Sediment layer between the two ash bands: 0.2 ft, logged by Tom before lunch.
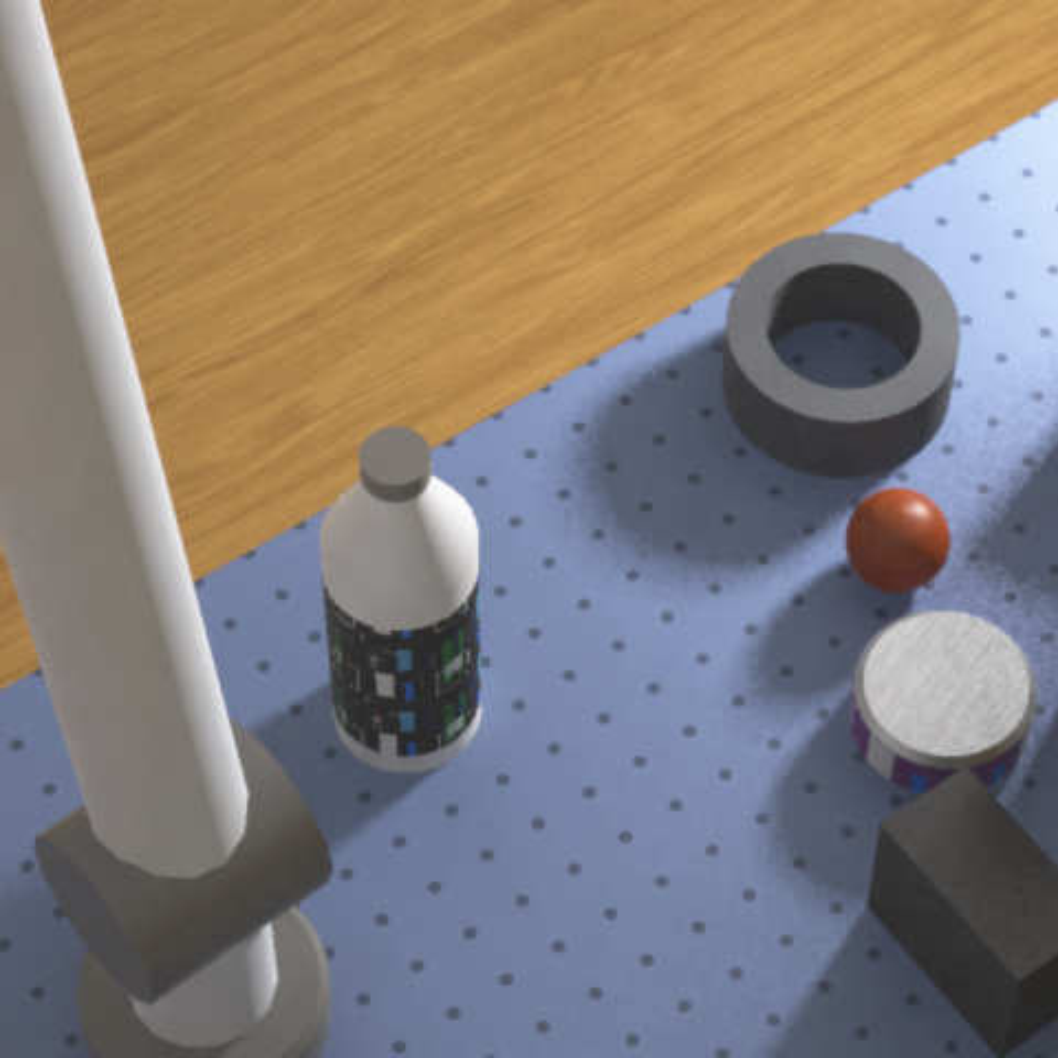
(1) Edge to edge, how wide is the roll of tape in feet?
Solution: I'd put it at 0.4 ft.
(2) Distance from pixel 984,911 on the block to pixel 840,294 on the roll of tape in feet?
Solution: Close to 1.2 ft.
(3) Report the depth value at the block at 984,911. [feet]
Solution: That's 5.4 ft.
